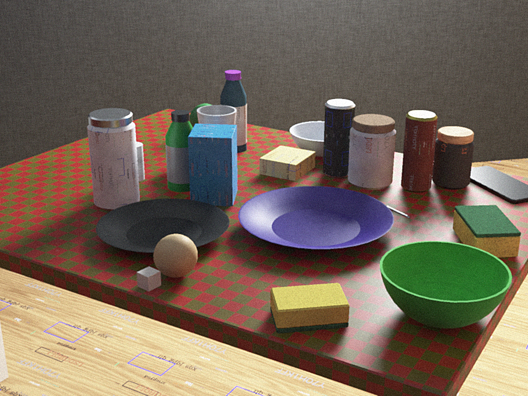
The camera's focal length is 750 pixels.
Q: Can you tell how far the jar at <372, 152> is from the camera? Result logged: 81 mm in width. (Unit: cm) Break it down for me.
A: Actual size = 8.1 cm (your figure)
Opposite edges: (349, 150), (394, 153)
Size in pixels = √((394 − 349)² + (153 − 150)²) = 45 px
Distance = focal length × actual size ÷ size in pixels = 750 × 8.1 ÷ 45 = 135.0 cm
